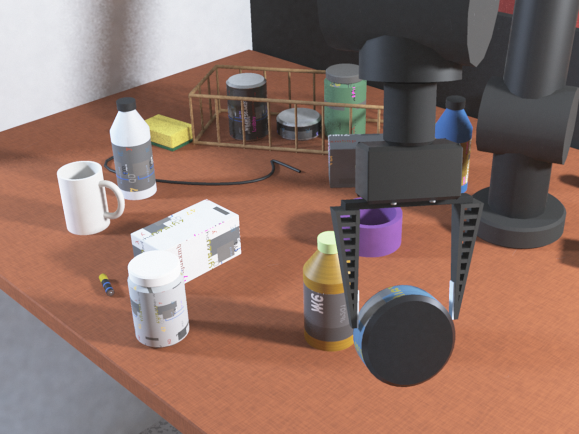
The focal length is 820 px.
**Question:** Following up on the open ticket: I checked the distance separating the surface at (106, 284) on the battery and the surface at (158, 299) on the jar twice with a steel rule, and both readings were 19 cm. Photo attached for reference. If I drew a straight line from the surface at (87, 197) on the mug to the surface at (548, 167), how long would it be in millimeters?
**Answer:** 733 mm

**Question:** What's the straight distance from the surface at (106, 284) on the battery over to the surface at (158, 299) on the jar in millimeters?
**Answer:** 190 mm

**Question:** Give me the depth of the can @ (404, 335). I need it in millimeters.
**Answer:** 764 mm

